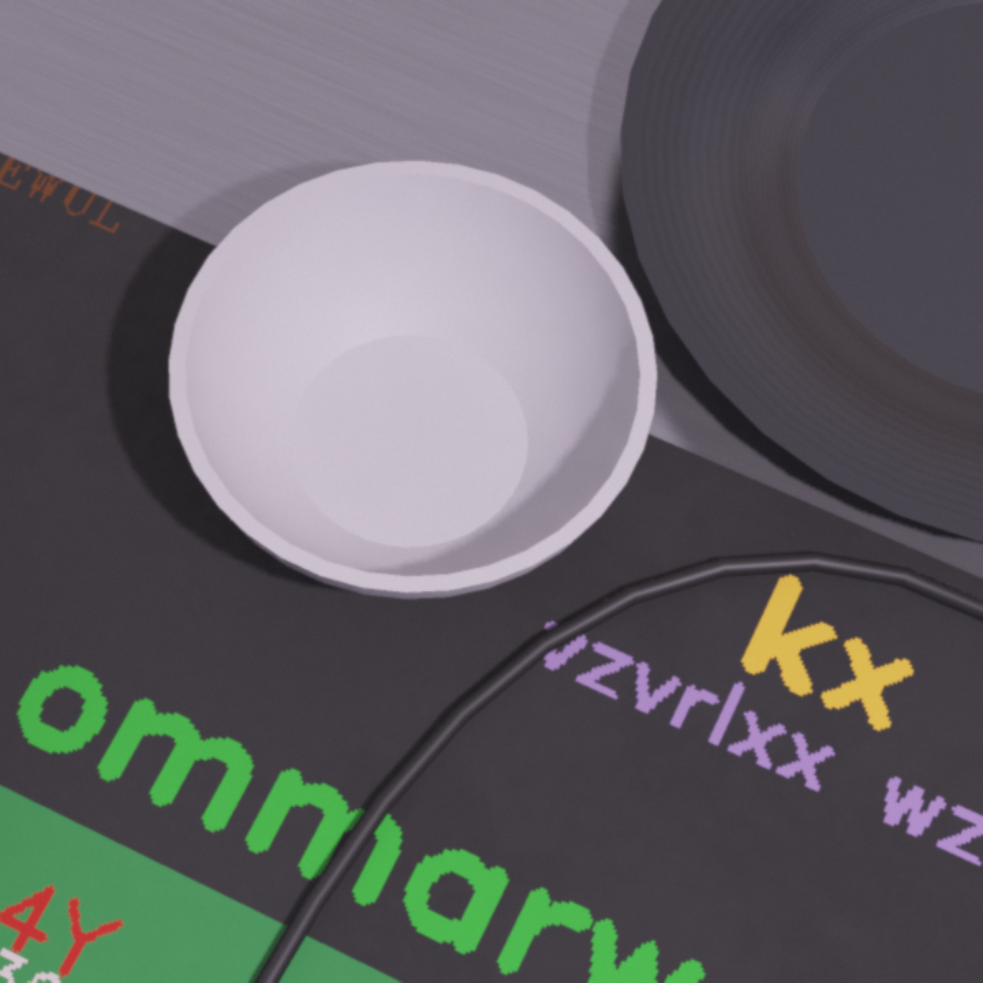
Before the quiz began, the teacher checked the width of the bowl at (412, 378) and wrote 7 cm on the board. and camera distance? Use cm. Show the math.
Physical size ≈ 7.0 cm (from the question)
Endpoints: (251, 215), (574, 538)
Apparent size = √((574 - 251)² + (538 - 215)²) = 457 px
Focal length ≈ 2540 px
Distance from the camera = focal length × physical size / apparent size = 2540 × 7.0 / 457 = 38.9 cm
